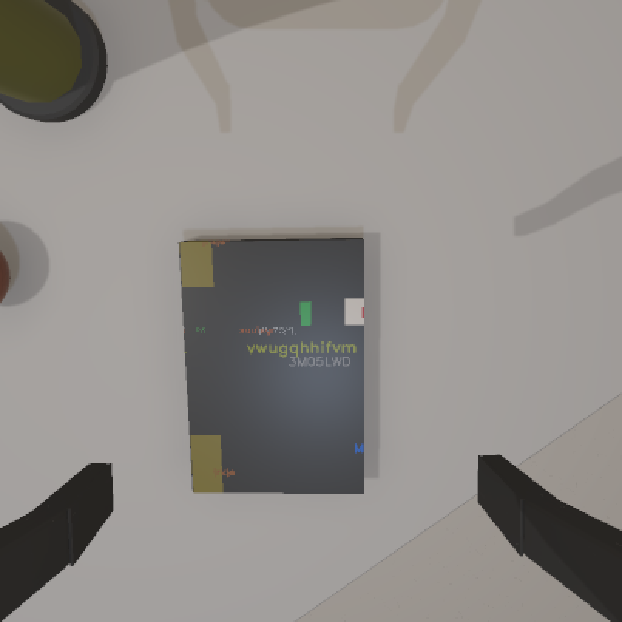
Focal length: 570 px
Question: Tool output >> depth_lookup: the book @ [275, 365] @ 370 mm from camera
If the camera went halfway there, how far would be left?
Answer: 185 mm.

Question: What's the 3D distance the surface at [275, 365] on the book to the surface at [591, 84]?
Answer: 262 mm.

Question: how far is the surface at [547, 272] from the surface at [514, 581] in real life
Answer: 846 mm.

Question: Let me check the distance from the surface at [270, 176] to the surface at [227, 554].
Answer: 273 mm.

